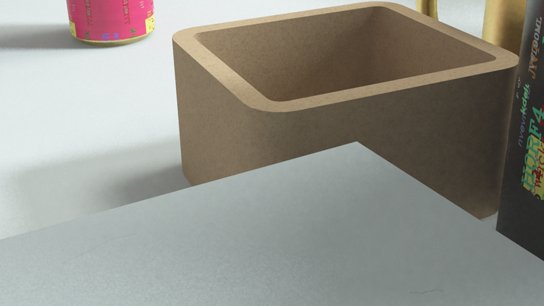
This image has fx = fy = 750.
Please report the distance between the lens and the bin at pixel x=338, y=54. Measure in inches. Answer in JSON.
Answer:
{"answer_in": 12.7}
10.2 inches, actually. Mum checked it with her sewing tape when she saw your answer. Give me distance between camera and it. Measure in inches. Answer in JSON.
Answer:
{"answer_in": 10.2}
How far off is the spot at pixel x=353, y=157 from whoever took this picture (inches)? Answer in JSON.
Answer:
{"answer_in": 6.5}
